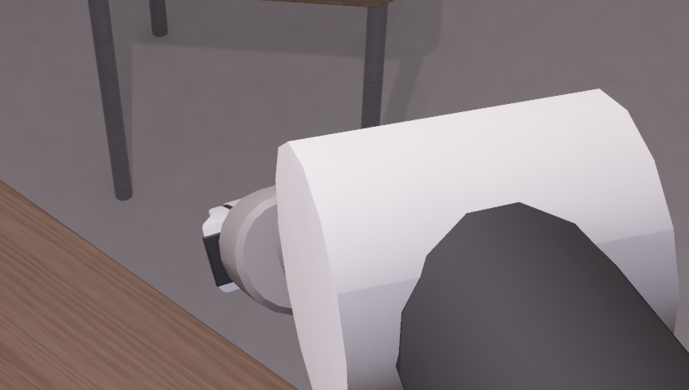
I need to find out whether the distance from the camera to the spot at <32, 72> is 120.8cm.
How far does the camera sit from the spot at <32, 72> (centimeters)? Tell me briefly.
238.2cm or so.
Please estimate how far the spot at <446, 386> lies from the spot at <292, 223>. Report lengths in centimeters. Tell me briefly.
I'd say 9cm.
